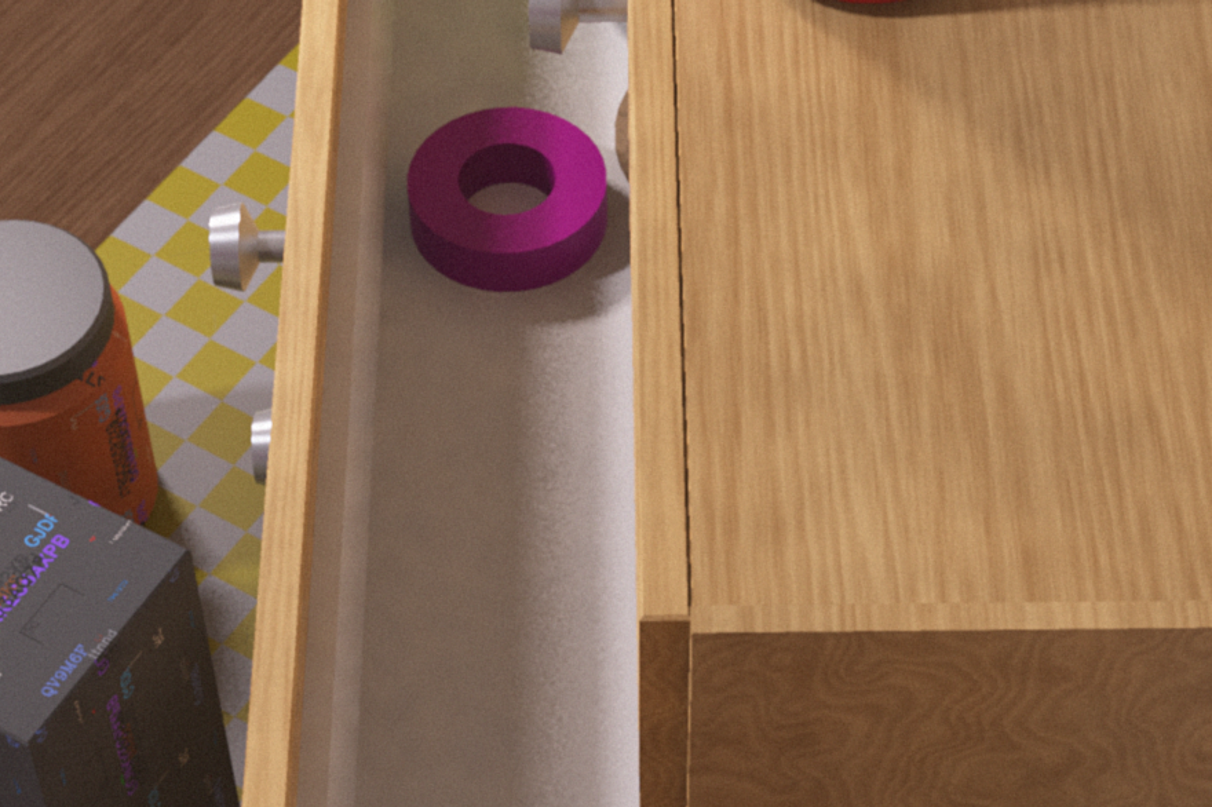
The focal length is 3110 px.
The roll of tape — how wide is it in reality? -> 64 millimeters
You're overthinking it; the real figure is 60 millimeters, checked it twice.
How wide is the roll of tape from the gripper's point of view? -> 60 millimeters
